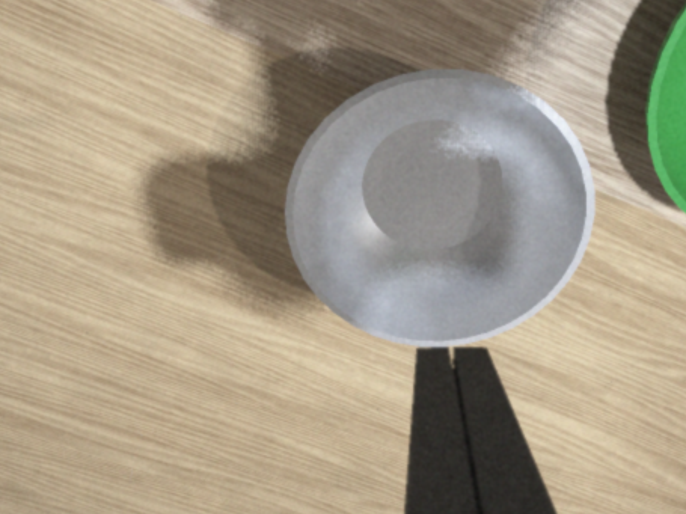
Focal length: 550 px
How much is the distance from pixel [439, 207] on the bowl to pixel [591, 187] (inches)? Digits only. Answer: 2.7
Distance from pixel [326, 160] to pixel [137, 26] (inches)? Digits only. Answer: 3.6
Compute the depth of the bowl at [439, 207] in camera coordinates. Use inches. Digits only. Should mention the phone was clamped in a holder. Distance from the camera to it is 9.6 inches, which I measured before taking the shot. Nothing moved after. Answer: 9.6
